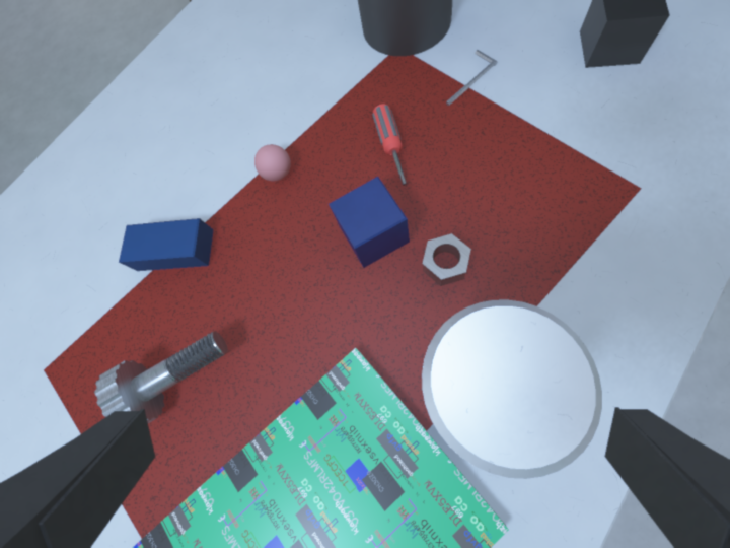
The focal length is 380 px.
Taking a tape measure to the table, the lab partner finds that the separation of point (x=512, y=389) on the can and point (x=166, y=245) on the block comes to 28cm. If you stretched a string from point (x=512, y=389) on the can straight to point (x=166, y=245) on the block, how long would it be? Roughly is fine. 28cm
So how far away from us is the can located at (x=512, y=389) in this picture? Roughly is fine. 16cm
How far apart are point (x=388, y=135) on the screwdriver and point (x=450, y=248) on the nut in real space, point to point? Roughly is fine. 11cm
